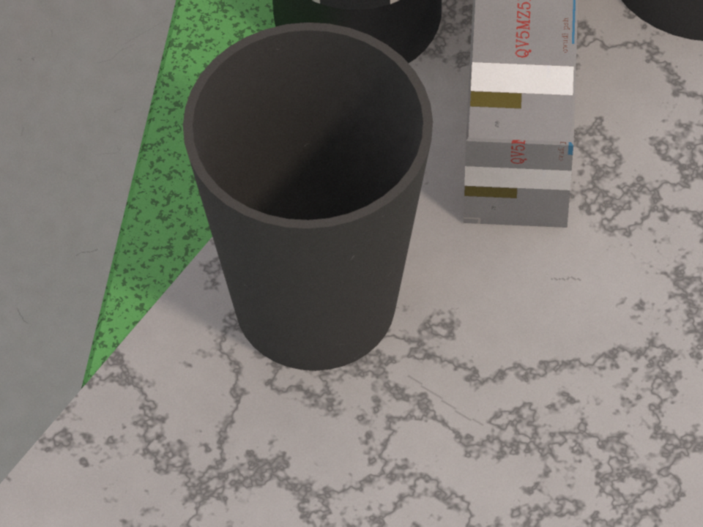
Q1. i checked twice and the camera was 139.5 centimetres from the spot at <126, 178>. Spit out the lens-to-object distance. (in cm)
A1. Depth: 139.5 centimetres.

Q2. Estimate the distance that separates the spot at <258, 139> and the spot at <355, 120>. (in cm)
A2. 2.3 centimetres

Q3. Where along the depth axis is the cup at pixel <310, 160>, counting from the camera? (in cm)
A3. Depth: 79.9 centimetres.

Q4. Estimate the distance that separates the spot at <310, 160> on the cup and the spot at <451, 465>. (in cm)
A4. It comes to 8 centimetres.

